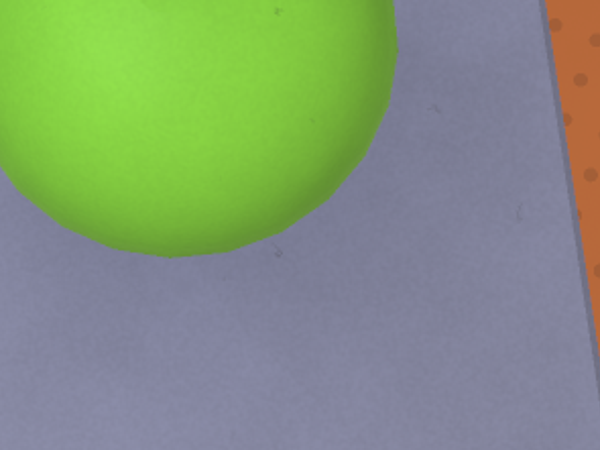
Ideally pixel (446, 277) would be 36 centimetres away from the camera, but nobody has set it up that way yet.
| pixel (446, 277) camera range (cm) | 80 |
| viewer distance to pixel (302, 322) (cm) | 80 |
